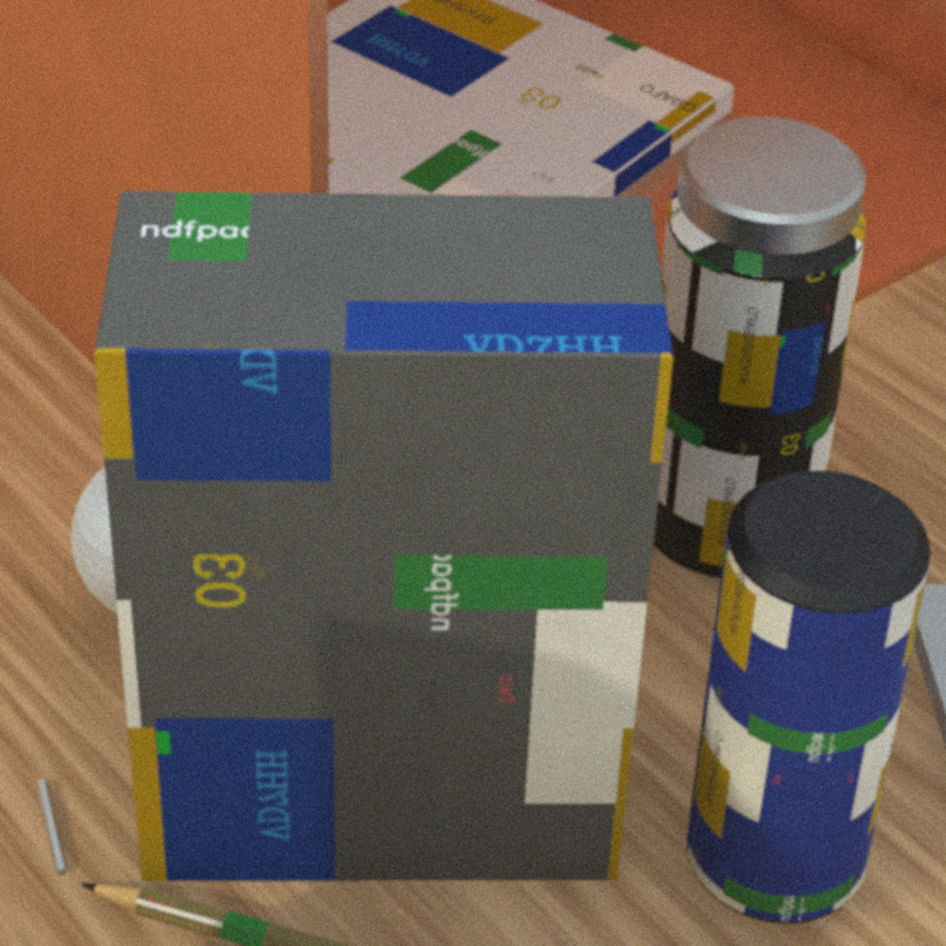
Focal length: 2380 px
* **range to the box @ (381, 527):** 60 centimetres.
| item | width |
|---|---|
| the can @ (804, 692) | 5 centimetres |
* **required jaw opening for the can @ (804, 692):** 5 centimetres.
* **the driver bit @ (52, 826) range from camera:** 68 centimetres.
